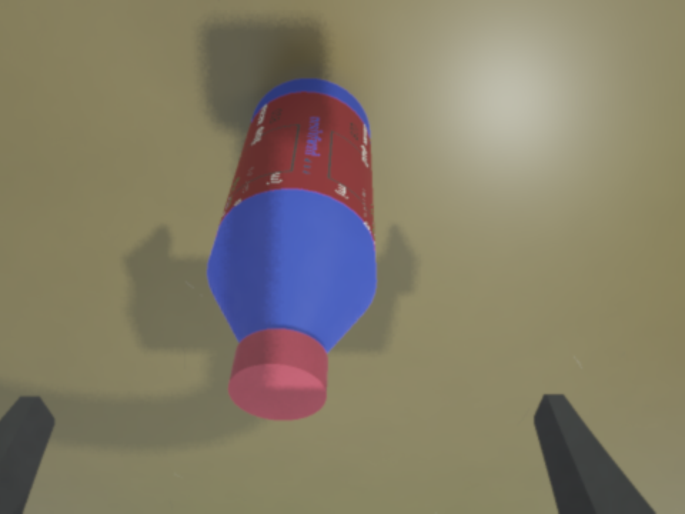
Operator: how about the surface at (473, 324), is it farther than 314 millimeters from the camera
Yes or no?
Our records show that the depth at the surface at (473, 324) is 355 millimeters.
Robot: Yes.
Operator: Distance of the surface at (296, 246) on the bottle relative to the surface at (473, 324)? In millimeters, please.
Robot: 222
